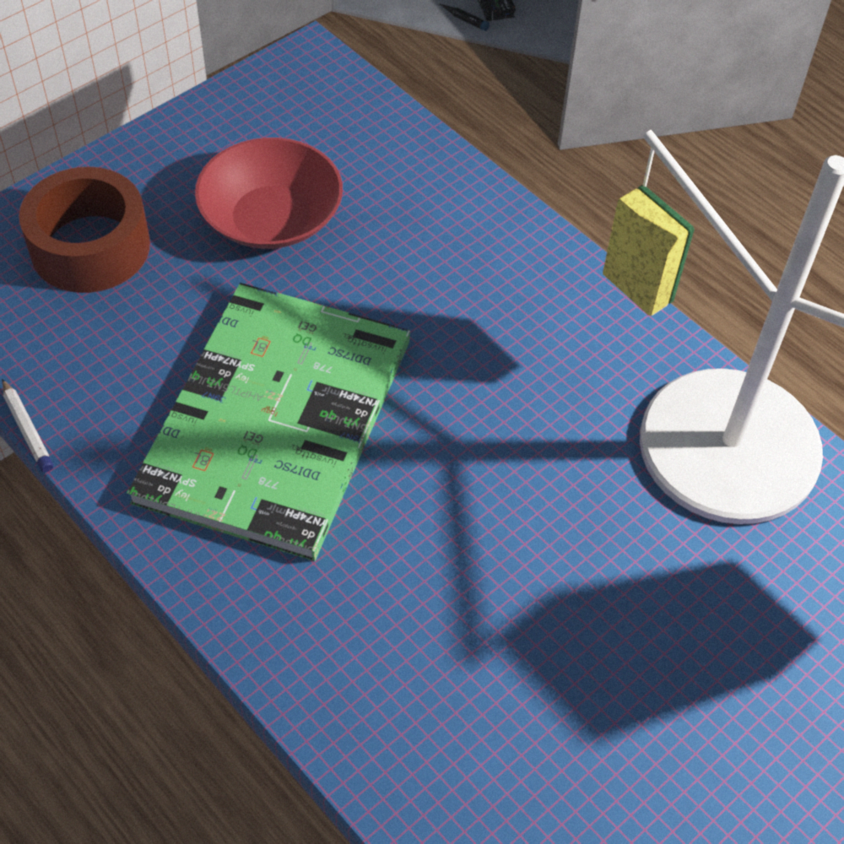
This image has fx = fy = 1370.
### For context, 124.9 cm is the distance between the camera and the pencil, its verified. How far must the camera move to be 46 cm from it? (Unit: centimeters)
78.9 cm

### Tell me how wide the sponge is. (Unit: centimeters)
~6.9 cm

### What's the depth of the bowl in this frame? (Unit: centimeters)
~143.4 cm

